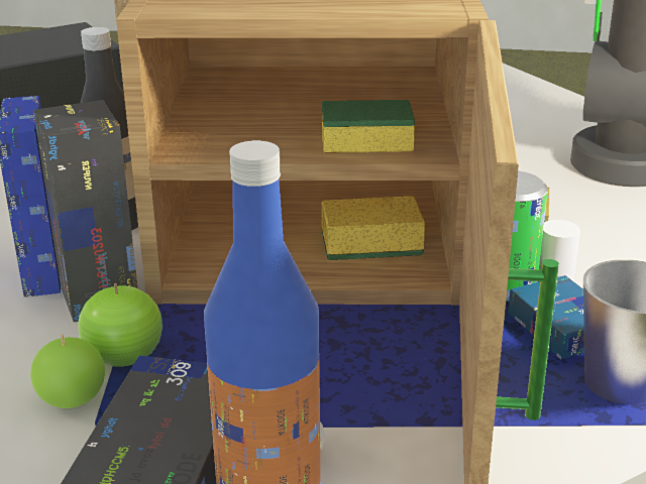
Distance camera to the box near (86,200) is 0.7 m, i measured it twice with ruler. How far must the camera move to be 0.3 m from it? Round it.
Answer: 0.4 m
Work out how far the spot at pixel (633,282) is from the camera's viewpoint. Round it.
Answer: around 0.67 m
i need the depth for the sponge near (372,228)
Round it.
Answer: around 0.78 m
